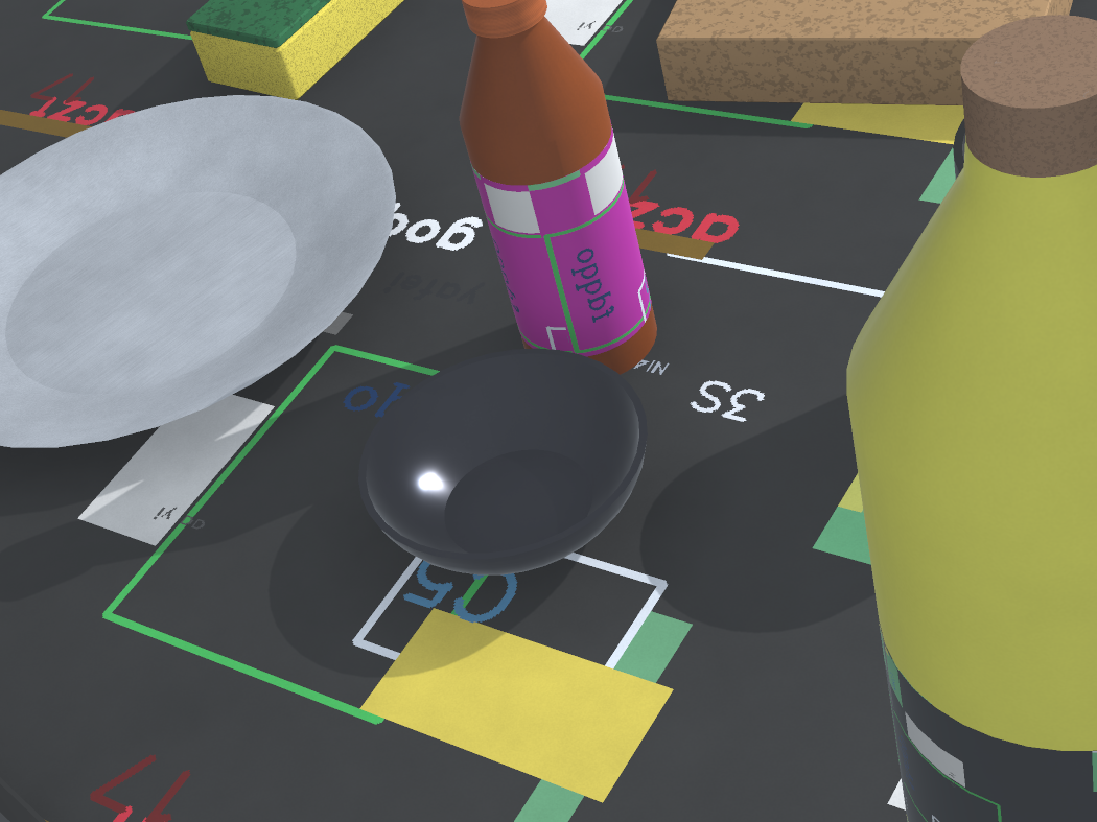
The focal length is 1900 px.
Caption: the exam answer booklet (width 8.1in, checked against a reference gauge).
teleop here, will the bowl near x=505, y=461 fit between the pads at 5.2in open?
yes
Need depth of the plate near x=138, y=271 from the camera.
36.6in
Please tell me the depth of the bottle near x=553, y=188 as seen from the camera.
28.5in
